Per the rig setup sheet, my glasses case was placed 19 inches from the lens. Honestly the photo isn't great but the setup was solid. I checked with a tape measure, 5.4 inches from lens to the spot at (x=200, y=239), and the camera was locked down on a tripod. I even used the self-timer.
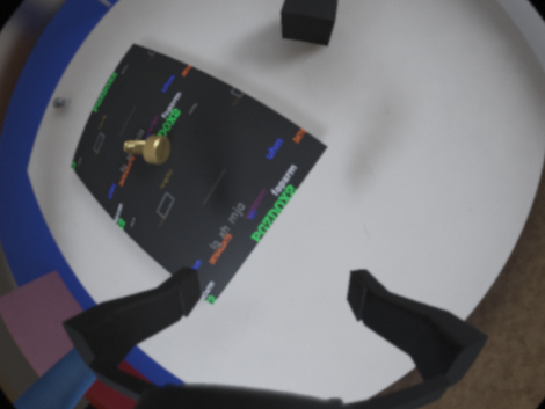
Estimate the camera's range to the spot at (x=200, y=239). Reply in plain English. The depth is 5.4 inches.
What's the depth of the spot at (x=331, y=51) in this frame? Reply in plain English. Depth: 5.1 inches.
